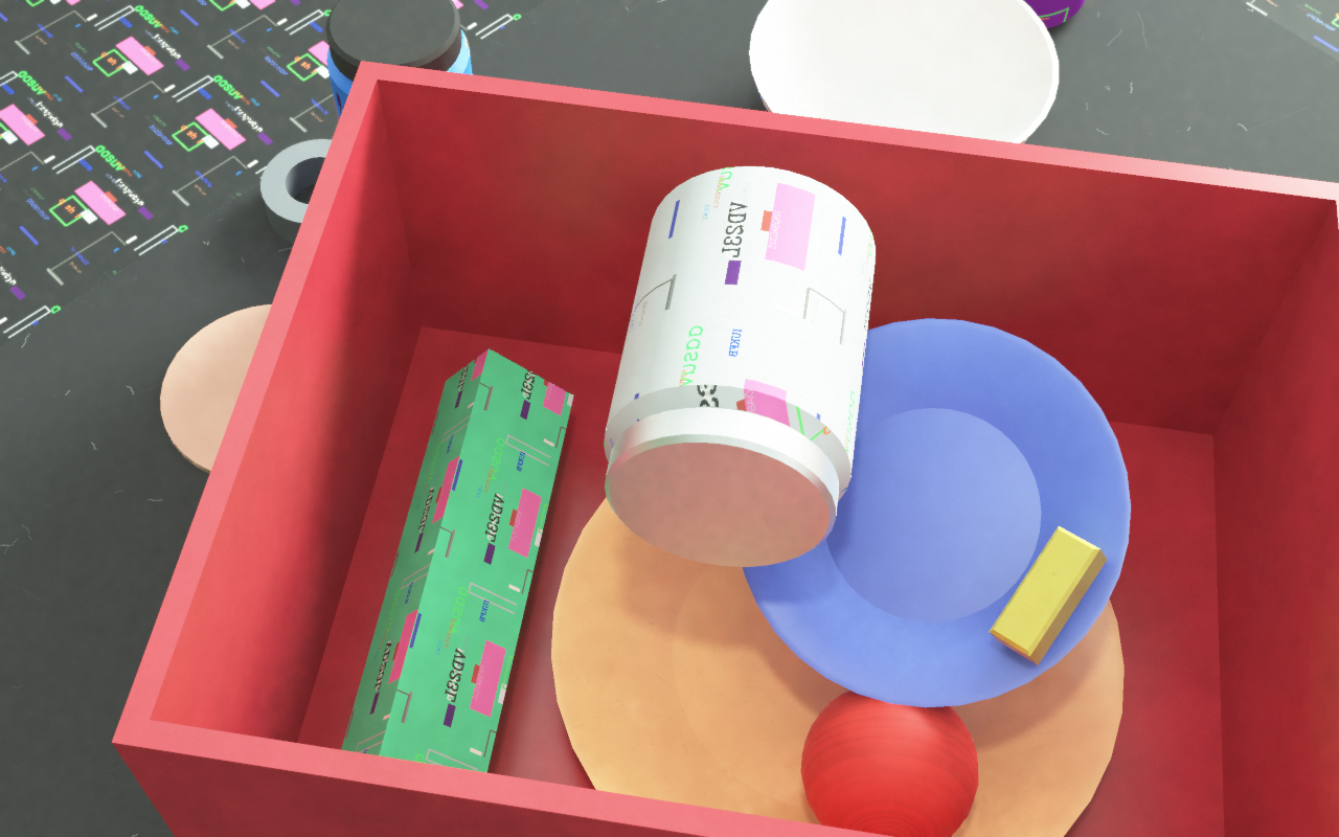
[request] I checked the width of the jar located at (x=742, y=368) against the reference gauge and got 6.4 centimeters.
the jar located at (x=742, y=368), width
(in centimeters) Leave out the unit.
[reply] 6.4
